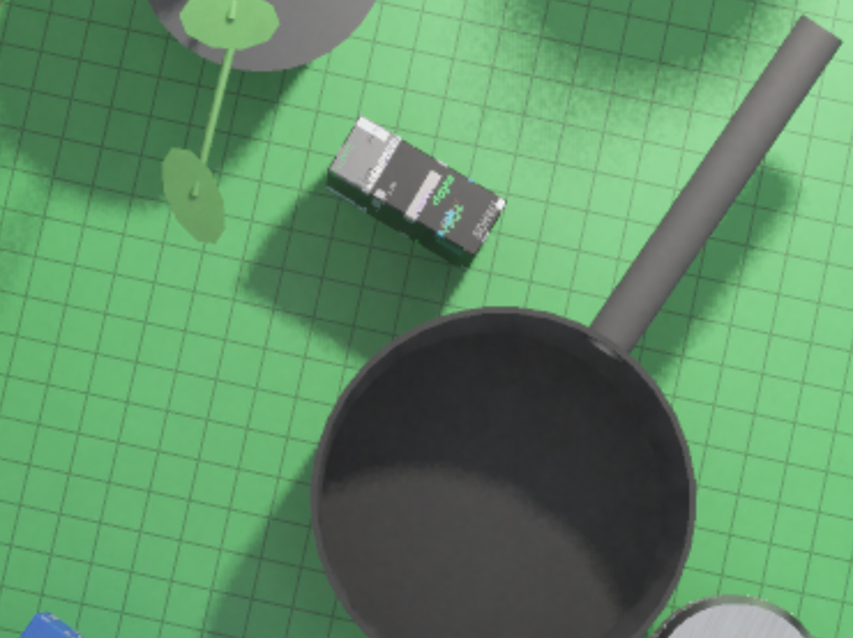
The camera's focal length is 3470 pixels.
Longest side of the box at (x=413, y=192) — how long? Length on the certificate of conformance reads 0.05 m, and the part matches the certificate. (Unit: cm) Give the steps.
Physical size = 5.0 cm (as stated)
There's nothing to calculate: the length is 5.0 cm.
